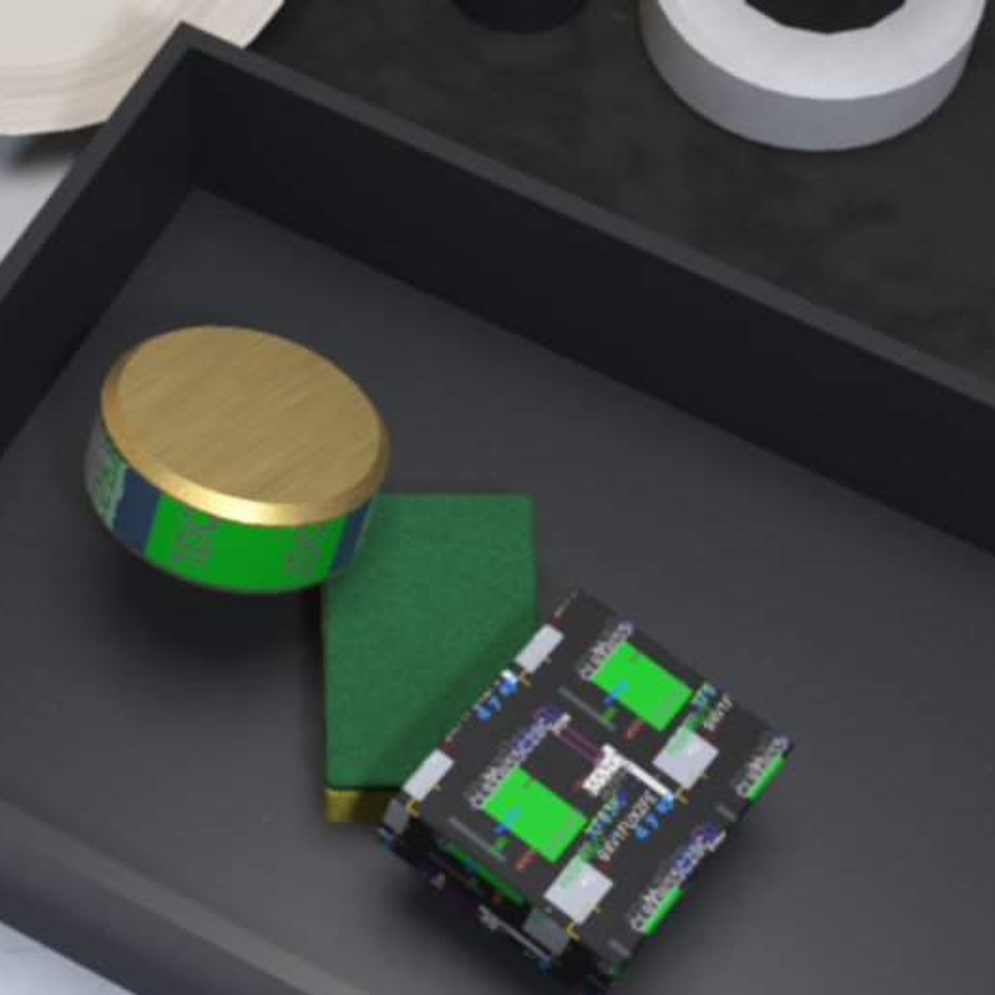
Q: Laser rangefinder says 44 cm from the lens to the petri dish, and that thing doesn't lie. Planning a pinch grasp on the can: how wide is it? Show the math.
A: Depth ≈ 78.2 cm
Edges: (97, 414), (374, 506)
Apparent size = sqrt((374 - 97)^2 + (506 - 414)^2) = 292 px
Focal length ≈ 2760 px
True size = depth * apparent size / focal length = 78.2 * 292 / 2760 = 8.3 cm
